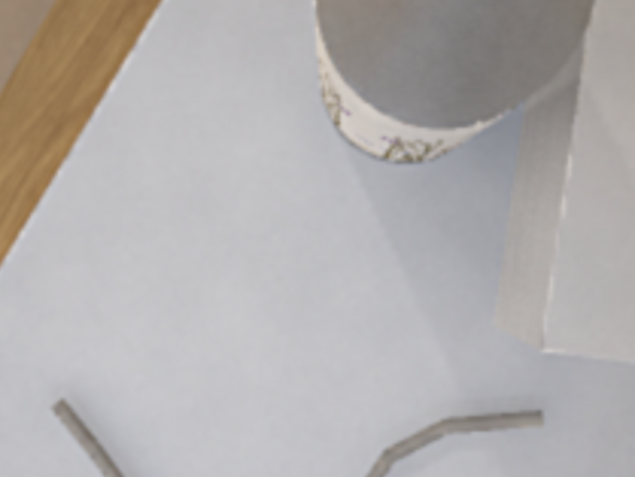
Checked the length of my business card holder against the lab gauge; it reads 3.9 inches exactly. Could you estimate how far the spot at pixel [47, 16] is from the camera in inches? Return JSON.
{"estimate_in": 47.2}

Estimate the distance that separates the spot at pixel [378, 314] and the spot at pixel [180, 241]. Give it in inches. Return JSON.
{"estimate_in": 3.2}

